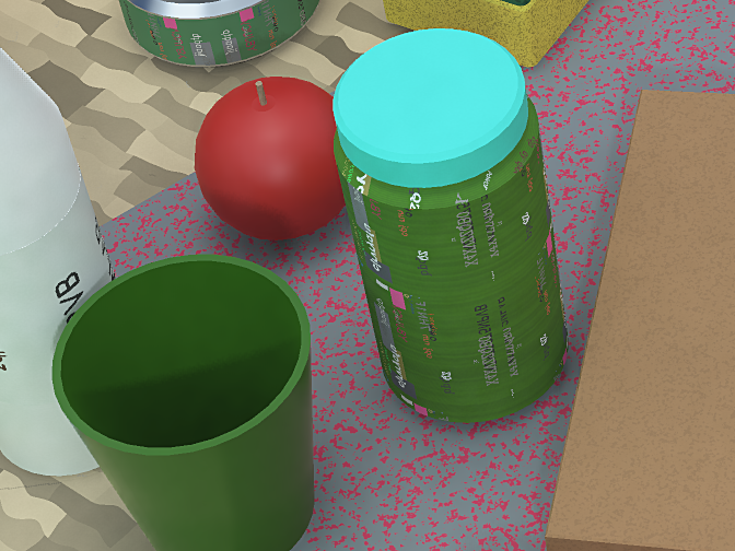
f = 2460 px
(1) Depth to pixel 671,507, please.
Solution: It's about 31 inches away.
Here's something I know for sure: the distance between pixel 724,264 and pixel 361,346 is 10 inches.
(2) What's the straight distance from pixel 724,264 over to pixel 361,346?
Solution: 10 inches
